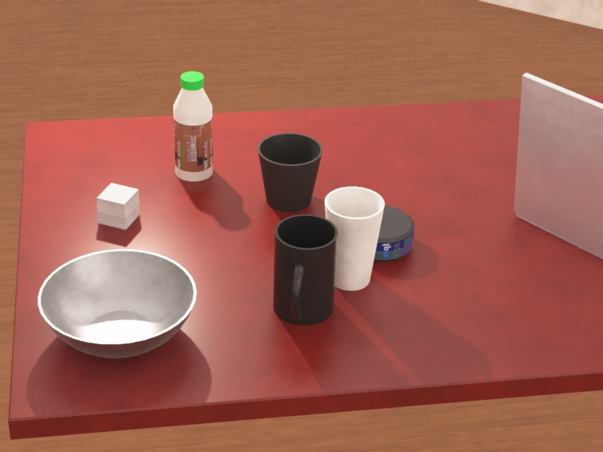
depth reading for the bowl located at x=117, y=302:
1.46 metres
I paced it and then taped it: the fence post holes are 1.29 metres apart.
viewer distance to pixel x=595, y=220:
1.55 metres
